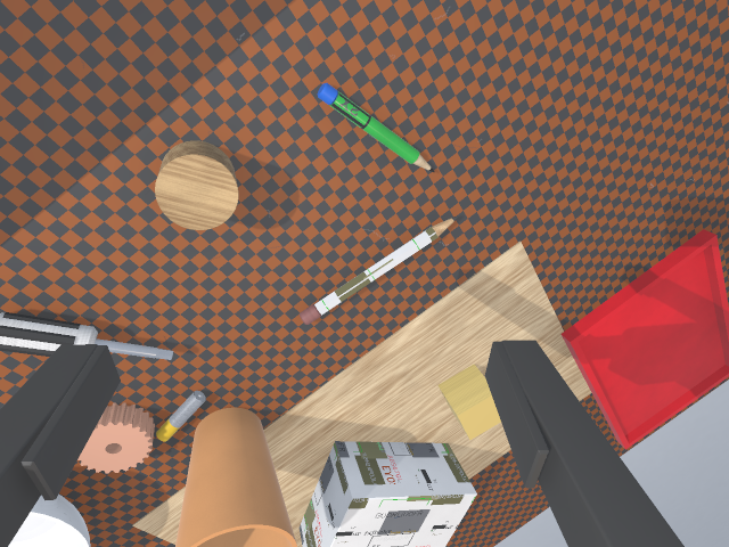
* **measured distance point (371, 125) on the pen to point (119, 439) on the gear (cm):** 26.6
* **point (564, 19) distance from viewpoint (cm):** 28.2
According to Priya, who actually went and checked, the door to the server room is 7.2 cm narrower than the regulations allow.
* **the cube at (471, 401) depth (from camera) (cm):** 37.5
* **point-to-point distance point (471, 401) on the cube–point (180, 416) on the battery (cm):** 22.5
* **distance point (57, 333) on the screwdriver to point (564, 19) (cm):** 35.8
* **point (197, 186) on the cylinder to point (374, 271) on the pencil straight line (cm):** 13.2
